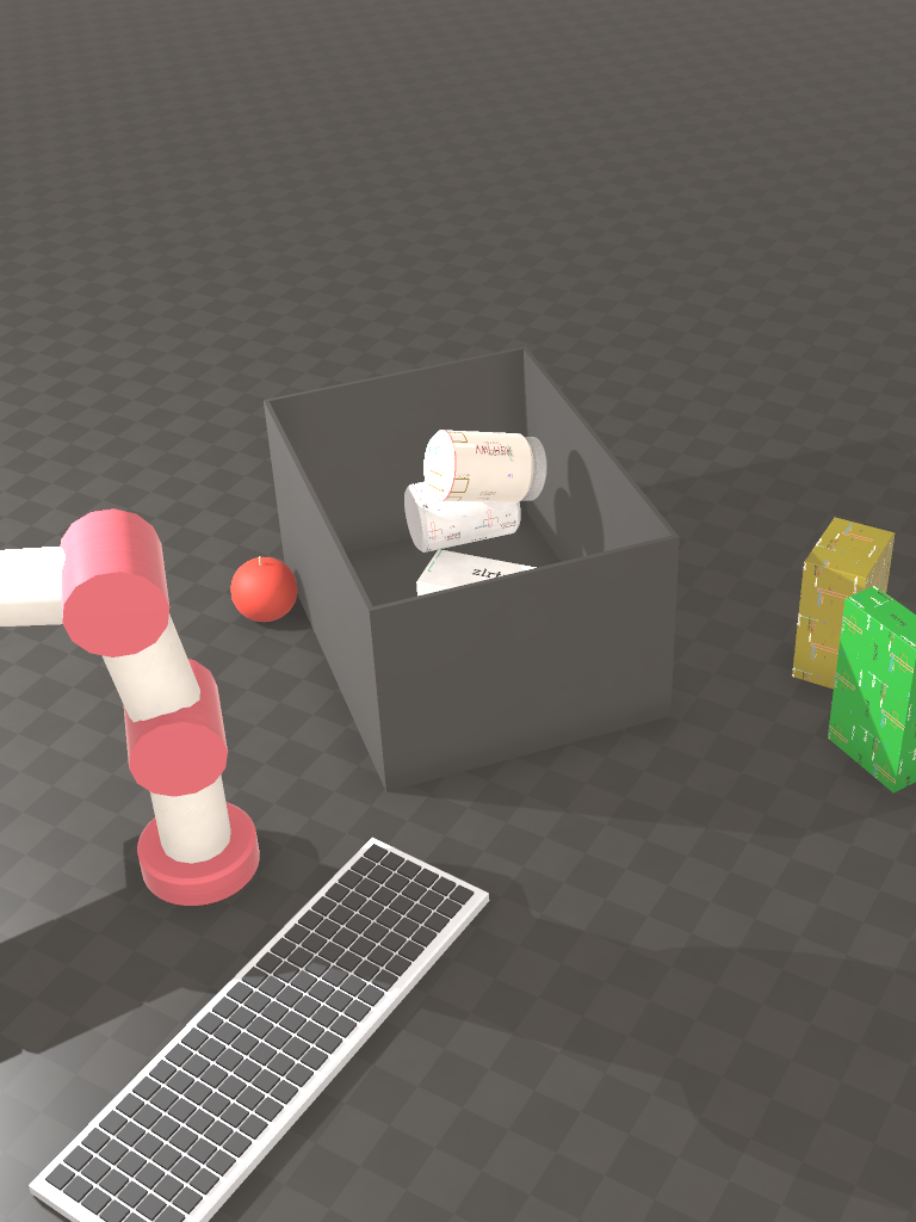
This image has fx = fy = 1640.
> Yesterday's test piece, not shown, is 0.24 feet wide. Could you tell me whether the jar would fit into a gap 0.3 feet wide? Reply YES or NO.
YES
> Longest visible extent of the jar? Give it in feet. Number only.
0.4
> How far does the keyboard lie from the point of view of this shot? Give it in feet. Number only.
4.4
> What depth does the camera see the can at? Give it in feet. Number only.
5.7
